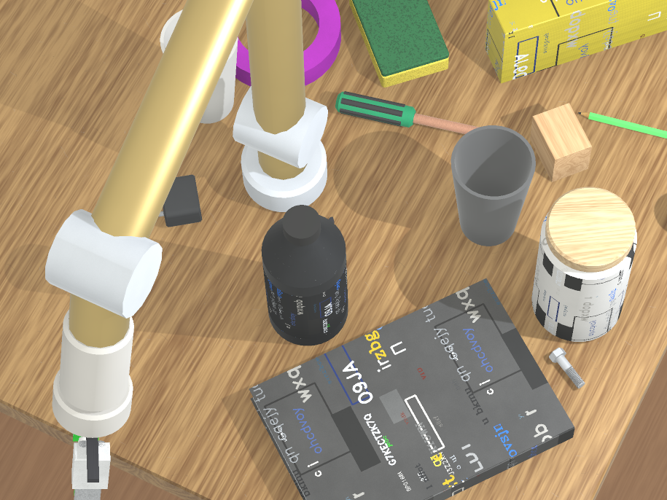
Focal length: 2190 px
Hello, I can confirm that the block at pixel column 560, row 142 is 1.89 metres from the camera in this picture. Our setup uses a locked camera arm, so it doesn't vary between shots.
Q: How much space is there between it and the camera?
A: That's 1.89 metres.
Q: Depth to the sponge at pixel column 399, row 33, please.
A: The depth is 1.96 metres.
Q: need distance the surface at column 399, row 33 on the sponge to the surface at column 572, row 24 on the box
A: 0.16 metres
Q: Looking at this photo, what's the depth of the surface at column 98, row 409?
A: 1.62 metres.
